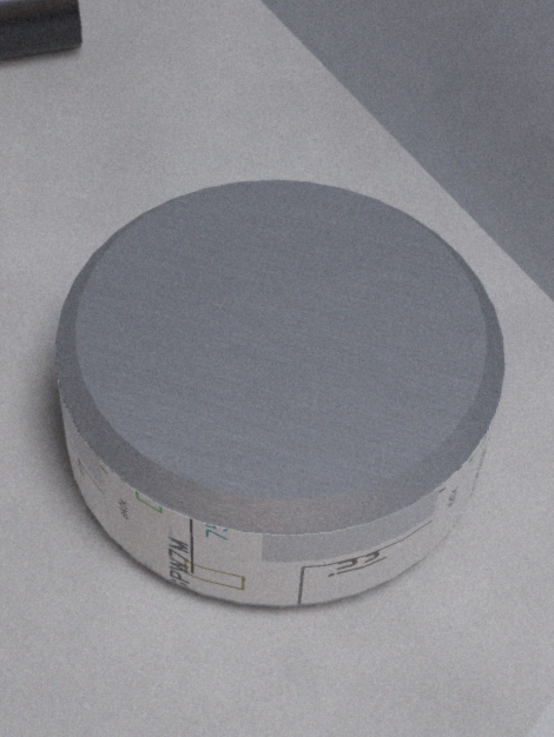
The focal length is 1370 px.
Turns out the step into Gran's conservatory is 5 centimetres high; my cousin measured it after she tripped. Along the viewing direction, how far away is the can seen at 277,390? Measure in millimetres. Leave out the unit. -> 247
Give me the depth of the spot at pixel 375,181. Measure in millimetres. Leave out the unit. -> 330
